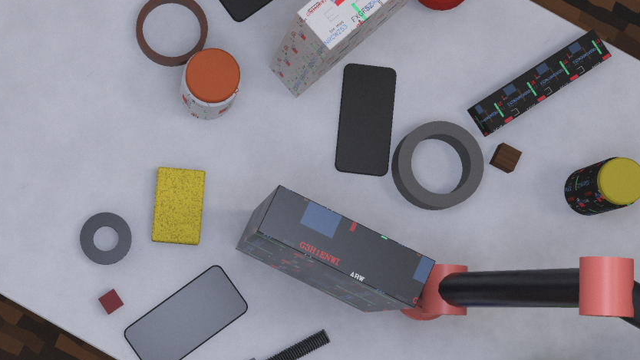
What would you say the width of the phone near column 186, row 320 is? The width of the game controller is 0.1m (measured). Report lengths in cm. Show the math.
Depth: about 178.8 cm
Endpoints: (168, 297), (202, 343)
Size in the image = sqrt((202 - 168)^2 + (343 - 297)^2) = 57 px
Focal length: about 1430 px
True size = depth * size in the image / focal length = 178.8 * 57 / 1430 = 7.1 cm
